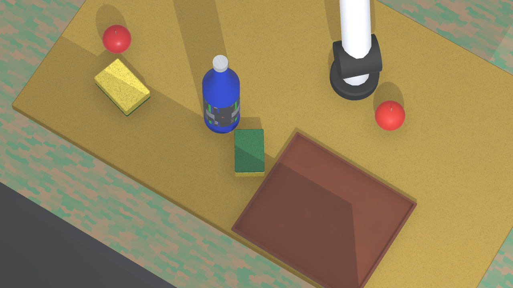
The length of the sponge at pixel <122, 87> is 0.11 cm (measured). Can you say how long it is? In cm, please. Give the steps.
0.11 cm can't be right, so I'll go by the picture.
Distance ≈ 384.3 cm
Edge pixels: (104, 68), (140, 105)
Size in the image = sqrt((140 - 104)^2 + (105 - 68)^2) = 52 px
Focal length ≈ 1830 px
Actual size = distance * size in the image / focal length = 384.3 * 52 / 1830 = 10.9 cm
